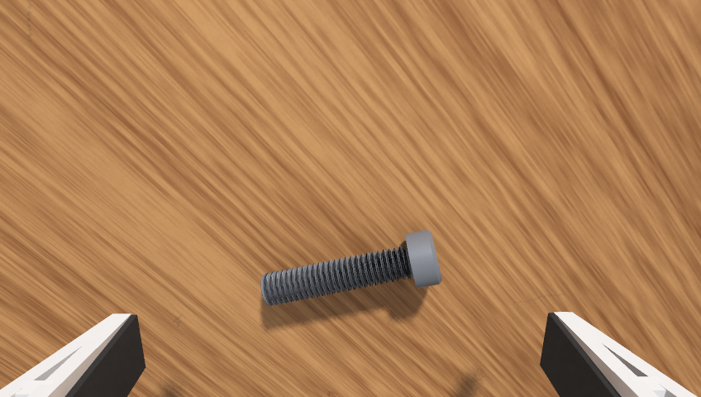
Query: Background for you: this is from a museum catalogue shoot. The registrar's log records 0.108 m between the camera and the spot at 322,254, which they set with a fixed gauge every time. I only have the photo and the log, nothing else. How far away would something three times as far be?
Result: 0.324 m.
